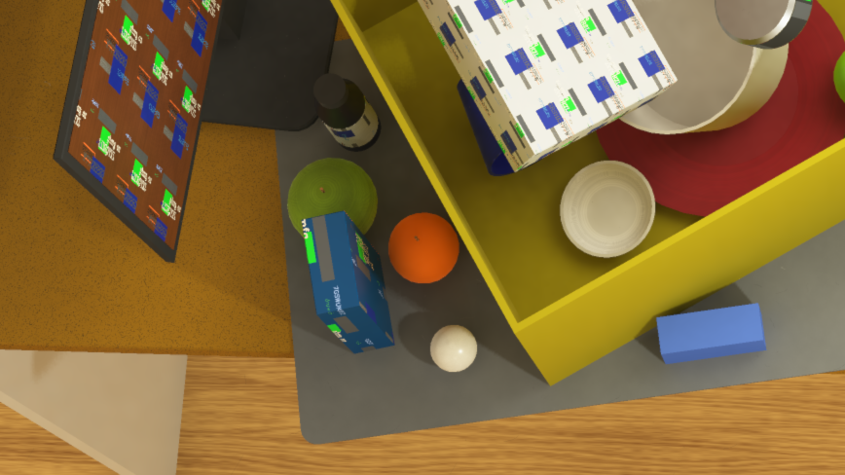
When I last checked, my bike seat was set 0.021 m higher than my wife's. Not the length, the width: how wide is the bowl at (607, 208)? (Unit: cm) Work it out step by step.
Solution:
Distance ~ 258.6 cm
Edges: (560, 208), (654, 208)
Size in pixels = 654 - 560 = 94 px
Focal length ~ 2810 px
Physical size = distance * size in pixels / focal length = 258.6 * 94 / 2810 = 8.7 cm
